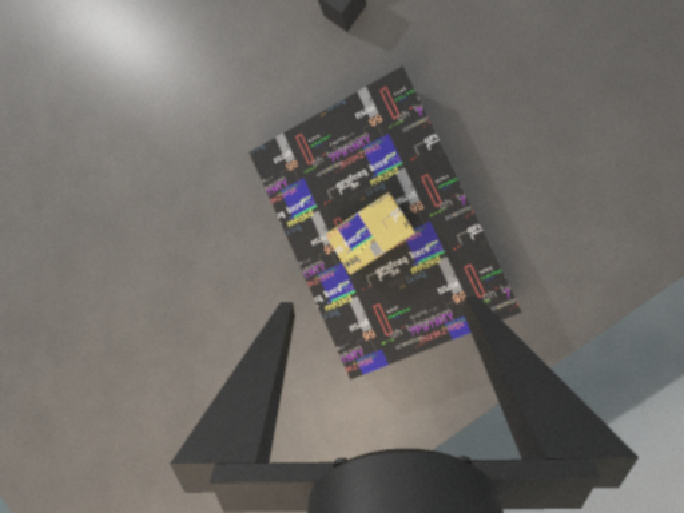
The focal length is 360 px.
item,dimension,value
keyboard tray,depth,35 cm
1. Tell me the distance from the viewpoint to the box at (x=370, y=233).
30.8 cm
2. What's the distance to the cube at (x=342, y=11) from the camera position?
33.9 cm
